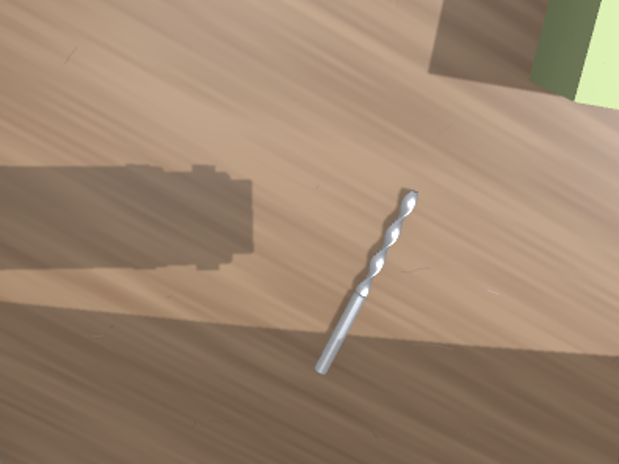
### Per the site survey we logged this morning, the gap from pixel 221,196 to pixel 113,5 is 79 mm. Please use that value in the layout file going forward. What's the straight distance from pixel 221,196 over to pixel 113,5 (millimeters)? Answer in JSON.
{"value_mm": 79}

